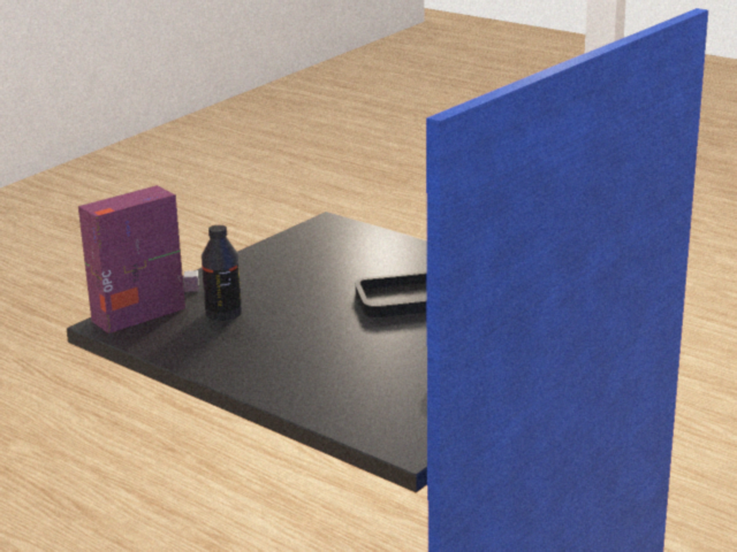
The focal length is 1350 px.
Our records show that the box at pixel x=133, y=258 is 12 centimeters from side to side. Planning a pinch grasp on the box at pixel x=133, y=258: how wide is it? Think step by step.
Physical span = 12.0 cm (as stated)
No estimate is needed, so the answer is 12.0 cm.
